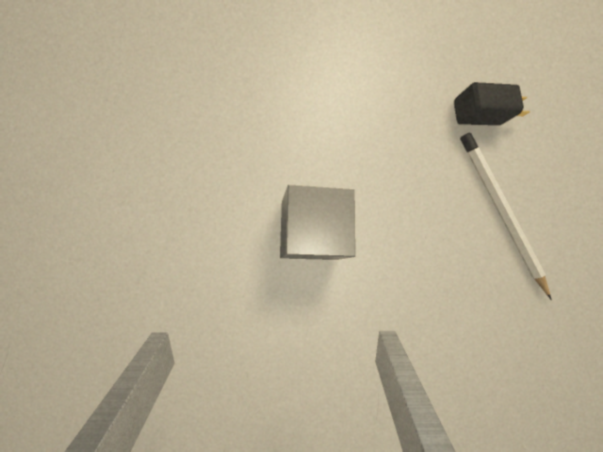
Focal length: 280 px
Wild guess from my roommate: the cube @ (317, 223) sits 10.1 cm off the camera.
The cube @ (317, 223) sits 15.9 cm from the camera.
